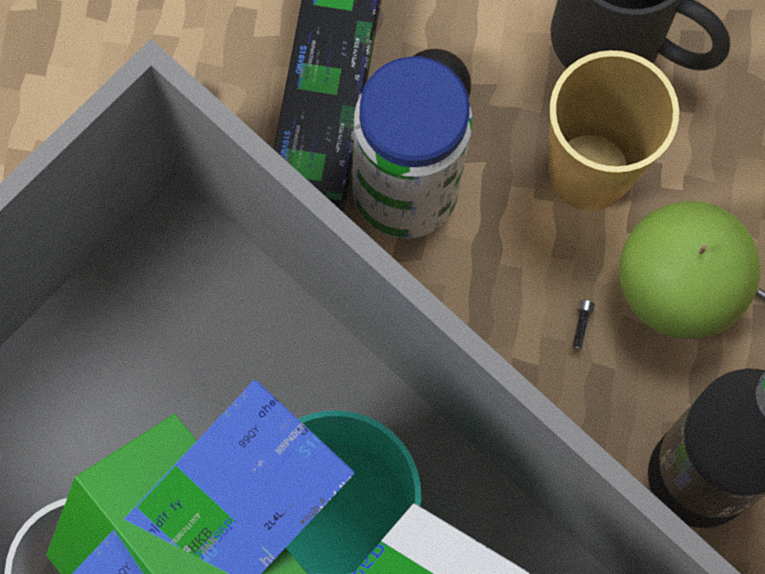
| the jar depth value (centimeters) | 98.2 |
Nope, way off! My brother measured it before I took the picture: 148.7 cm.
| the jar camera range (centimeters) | 148.7 |
